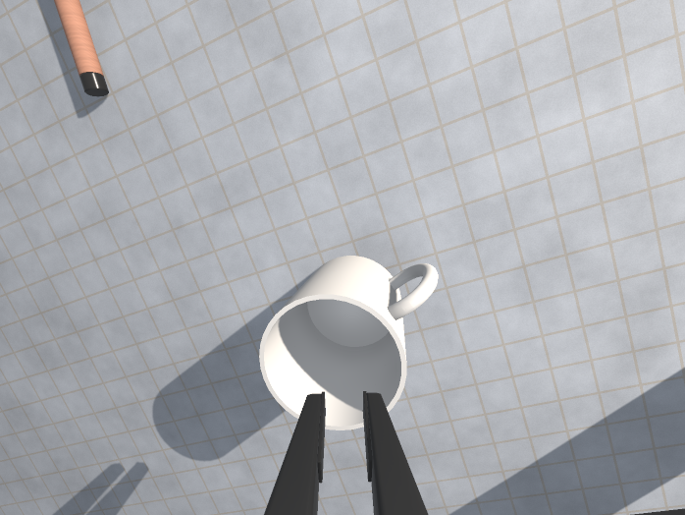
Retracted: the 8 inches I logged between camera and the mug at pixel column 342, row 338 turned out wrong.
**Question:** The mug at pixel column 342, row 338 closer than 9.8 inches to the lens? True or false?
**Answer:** False.

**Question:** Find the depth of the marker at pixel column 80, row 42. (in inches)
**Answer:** Approx. 10.4 inches.

